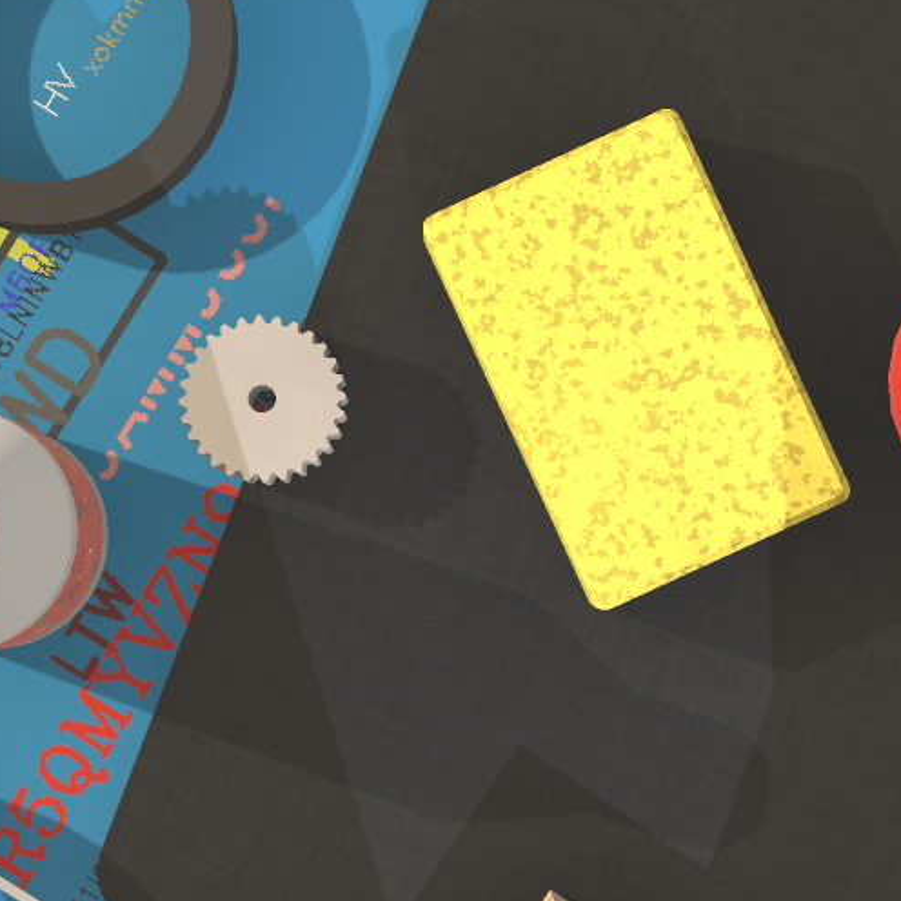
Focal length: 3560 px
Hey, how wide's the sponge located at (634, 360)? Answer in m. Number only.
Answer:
0.07
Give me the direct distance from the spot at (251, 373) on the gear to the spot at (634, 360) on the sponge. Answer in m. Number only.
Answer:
0.096
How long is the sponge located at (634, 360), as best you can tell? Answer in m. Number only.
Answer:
0.106
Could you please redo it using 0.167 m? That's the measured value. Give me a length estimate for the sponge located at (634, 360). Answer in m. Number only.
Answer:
0.167
